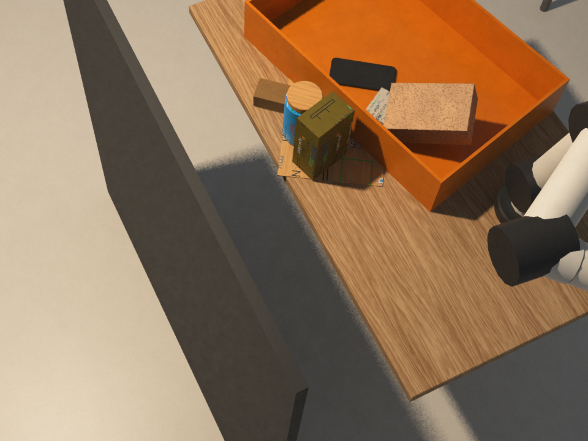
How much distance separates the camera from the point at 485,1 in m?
3.16 meters

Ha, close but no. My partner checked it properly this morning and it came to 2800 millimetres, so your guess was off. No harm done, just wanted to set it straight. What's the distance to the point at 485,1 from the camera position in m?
2.8 meters

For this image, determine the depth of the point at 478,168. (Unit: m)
1.77 meters

